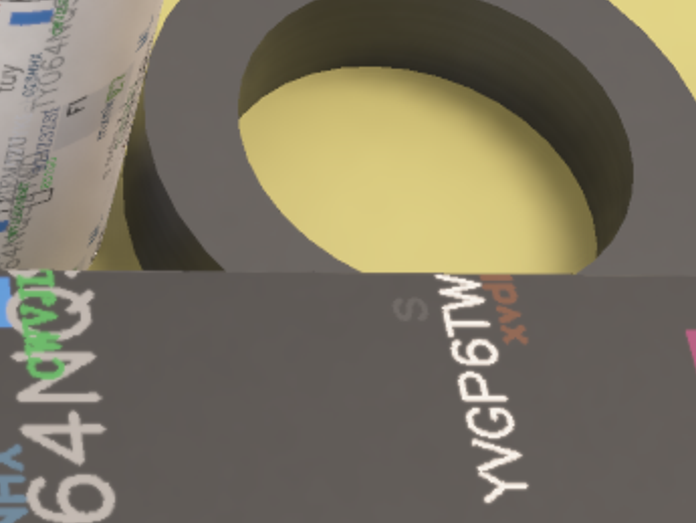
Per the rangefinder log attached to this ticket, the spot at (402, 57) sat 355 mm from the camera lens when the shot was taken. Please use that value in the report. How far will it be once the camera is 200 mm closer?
155 mm
